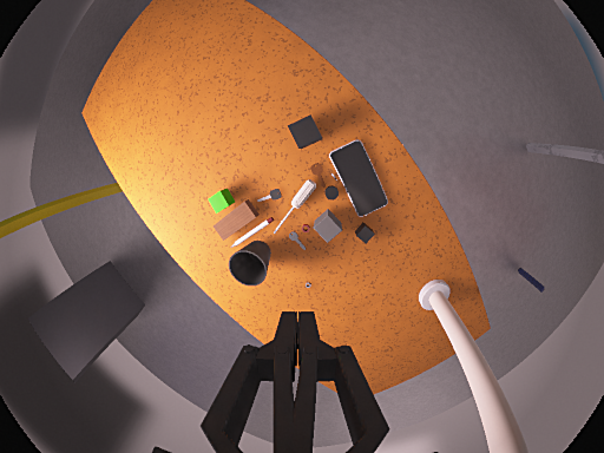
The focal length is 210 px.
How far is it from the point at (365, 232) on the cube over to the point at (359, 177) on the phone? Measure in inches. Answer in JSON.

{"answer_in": 4.5}

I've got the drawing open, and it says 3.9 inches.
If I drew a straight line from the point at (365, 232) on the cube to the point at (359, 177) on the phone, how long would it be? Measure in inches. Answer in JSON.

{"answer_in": 3.9}

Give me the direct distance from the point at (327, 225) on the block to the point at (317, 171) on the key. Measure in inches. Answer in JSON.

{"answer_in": 3.9}

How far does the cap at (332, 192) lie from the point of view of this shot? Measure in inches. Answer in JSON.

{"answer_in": 14.5}

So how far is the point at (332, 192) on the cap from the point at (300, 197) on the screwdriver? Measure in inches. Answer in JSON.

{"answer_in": 2.2}

